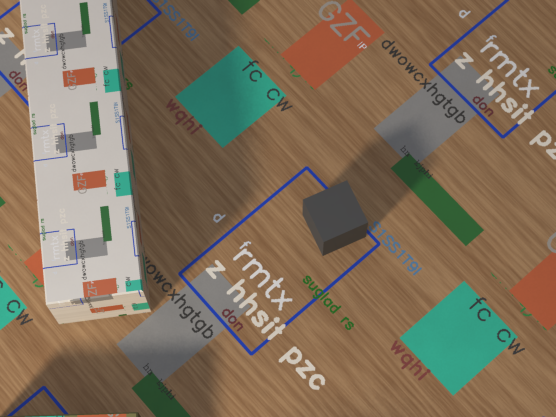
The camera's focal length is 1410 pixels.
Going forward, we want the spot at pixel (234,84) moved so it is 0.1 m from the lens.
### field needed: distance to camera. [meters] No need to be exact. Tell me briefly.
Close to 0.77 m.

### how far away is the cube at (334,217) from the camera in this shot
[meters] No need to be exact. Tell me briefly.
0.72 m, roughly.

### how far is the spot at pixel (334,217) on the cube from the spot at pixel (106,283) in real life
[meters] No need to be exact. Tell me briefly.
Close to 0.12 m.

